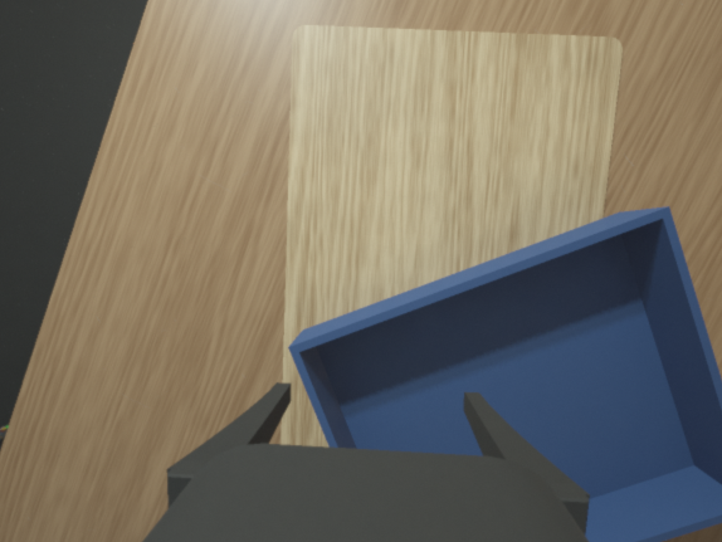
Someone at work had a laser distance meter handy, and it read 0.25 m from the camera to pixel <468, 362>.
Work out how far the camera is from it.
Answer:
0.25 m
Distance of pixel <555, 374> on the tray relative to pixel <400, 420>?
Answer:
0.125 m
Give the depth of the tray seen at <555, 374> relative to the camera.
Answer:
0.247 m
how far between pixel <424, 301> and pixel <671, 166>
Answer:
0.212 m
